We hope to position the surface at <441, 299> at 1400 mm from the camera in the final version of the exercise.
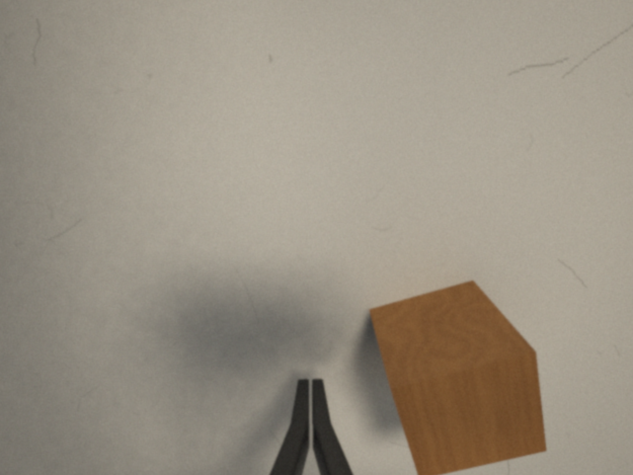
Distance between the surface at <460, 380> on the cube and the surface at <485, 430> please ~23 mm
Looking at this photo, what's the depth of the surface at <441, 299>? ~134 mm
